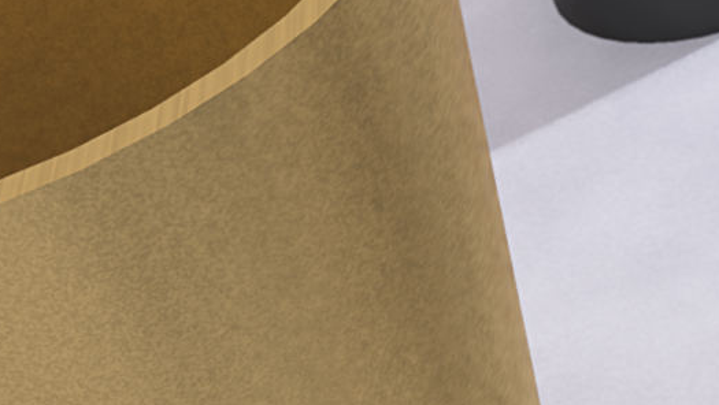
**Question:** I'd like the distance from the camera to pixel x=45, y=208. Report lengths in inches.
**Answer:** It's 5.3 inches away.

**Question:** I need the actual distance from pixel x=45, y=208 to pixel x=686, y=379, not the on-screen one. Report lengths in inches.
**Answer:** Looks like 6 inches.

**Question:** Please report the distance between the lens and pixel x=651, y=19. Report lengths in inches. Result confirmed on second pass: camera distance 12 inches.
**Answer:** 12 inches.

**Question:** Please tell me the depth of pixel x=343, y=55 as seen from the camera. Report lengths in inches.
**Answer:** 5.1 inches.

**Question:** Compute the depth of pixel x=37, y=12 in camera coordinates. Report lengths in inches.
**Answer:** That's 7.3 inches.

